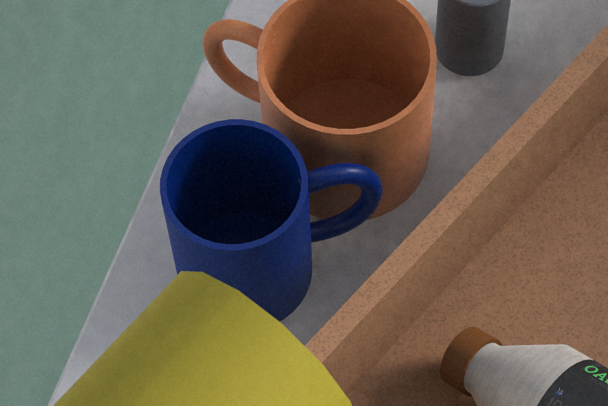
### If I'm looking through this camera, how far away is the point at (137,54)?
Roughly 59.6in.

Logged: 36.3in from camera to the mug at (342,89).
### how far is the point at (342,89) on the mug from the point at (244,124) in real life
Roughly 4.8in.

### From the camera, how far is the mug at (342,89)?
36.3in.

